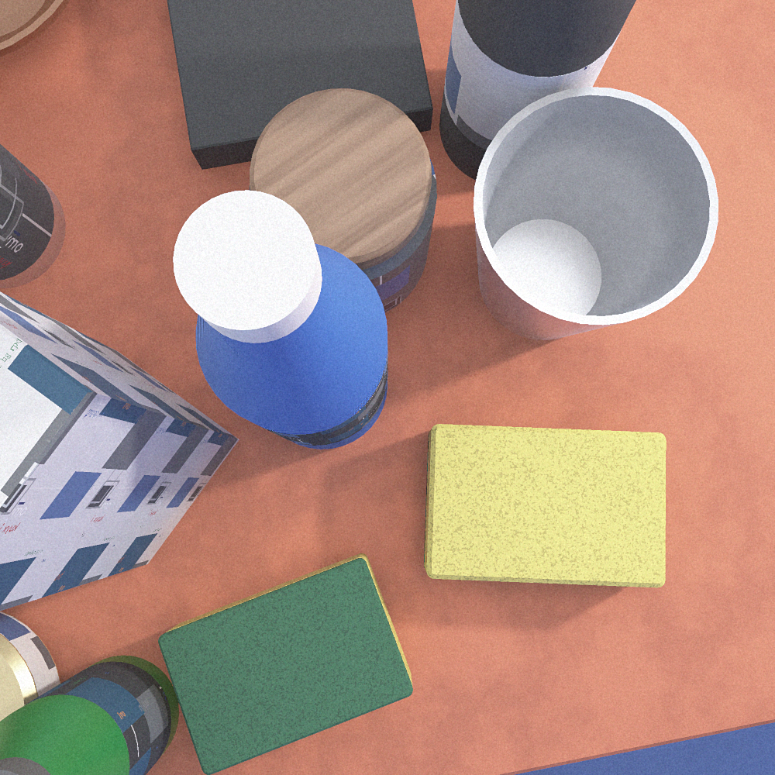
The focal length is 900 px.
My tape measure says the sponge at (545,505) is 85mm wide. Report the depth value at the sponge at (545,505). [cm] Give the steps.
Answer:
True span ≈ 8.5 cm, as given
Edge pixels: (543, 582), (549, 429)
Span in pixels = √((549 - 543)² + (582 - 429)²) = 153 px
Depth = focal length · true span / span in pixels = 900 · 8.5 / 153 = 50.0 cm
